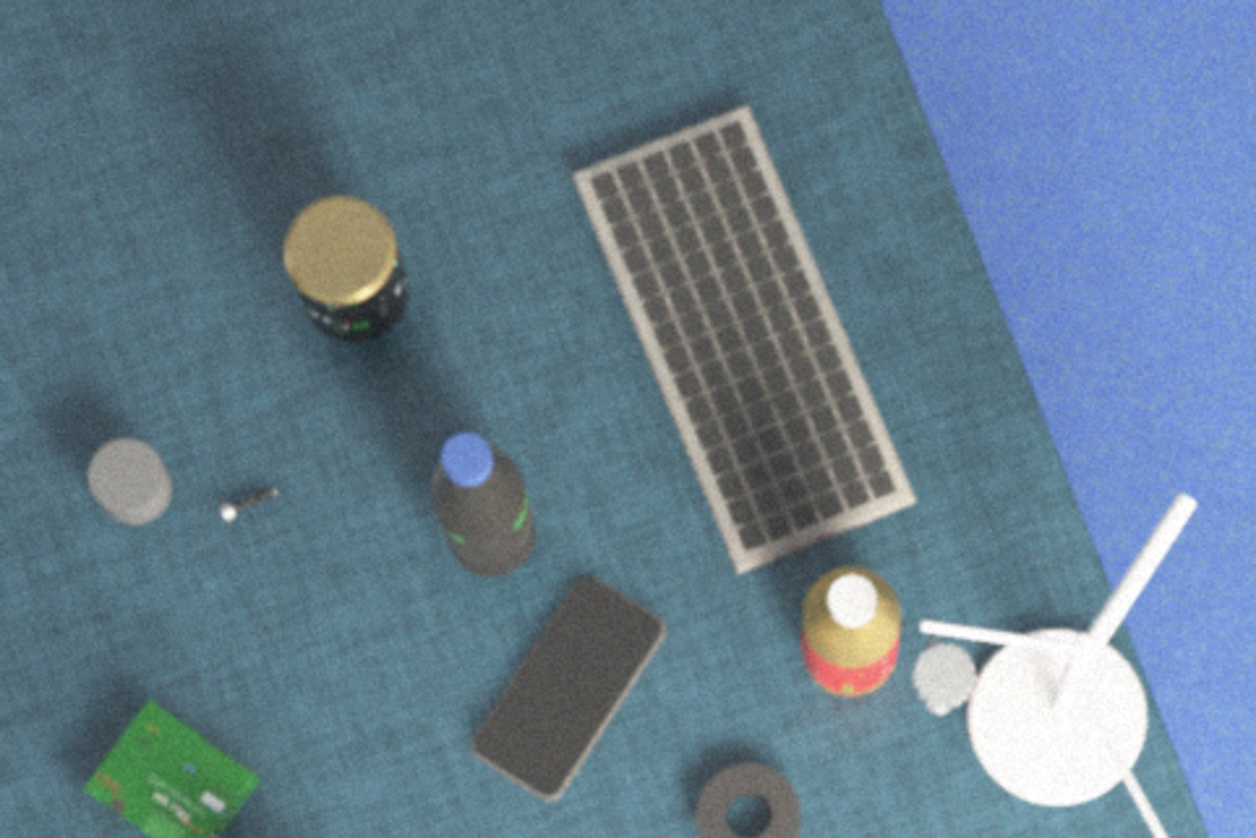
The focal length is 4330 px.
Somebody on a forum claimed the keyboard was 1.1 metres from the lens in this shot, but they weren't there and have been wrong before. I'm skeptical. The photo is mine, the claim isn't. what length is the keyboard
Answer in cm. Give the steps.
Distance: about 294.8 cm
Edges: (661, 139), (826, 537)
Size in the image = sqrt((826 - 661)^2 + (537 - 139)^2) = 431 px
Real size = distance * size in the image / focal length = 294.8 * 431 / 4330 = 29.3 cm
